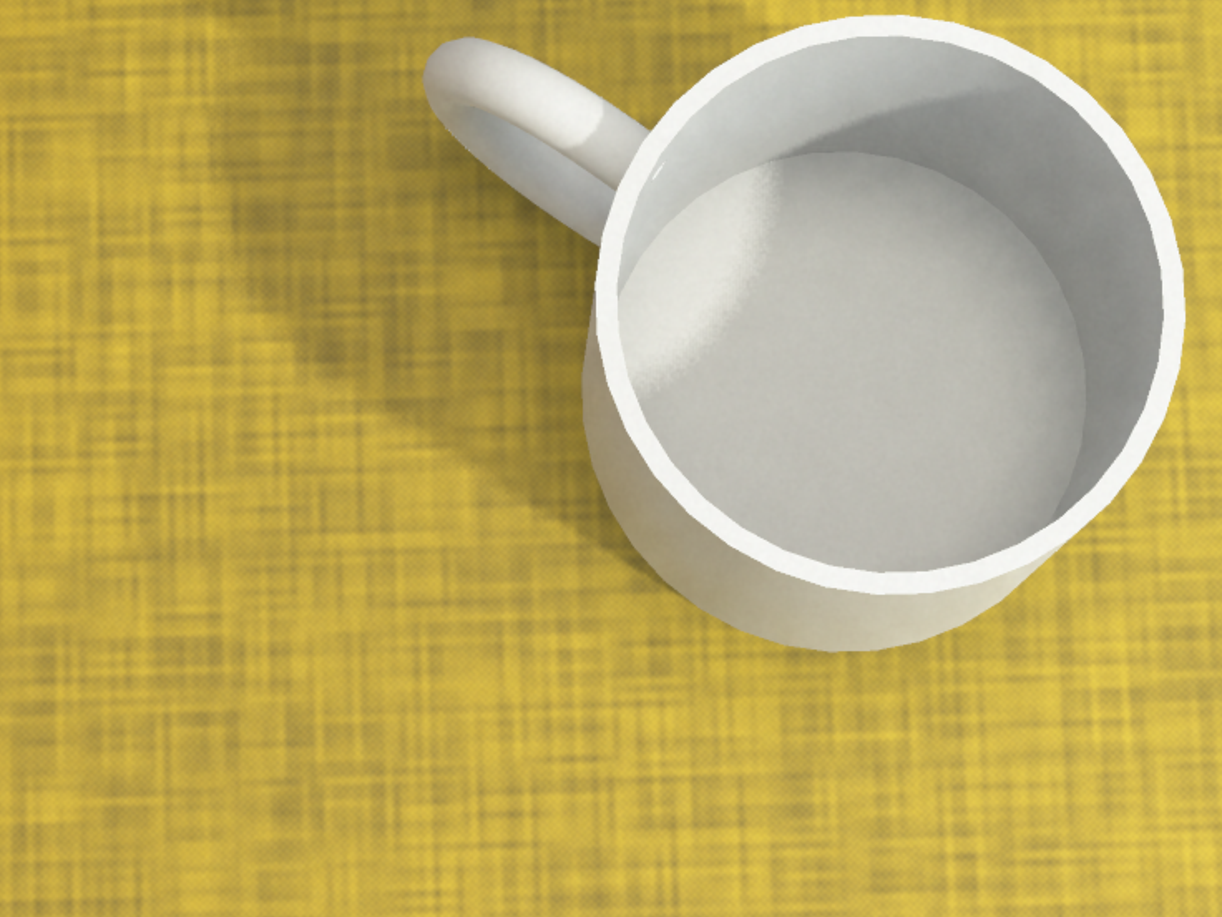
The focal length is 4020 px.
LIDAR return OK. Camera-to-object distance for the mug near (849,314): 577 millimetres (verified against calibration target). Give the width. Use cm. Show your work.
Depth ≈ 57.7 cm (your figure)
Opposite edges: (583, 387), (1130, 143)
Span in pixels = √((1130 - 583)² + (387 - 143)²) = 599 px
Physical span = depth · span in pixels / focal length = 57.7 · 599 / 4020 = 8.6 cm
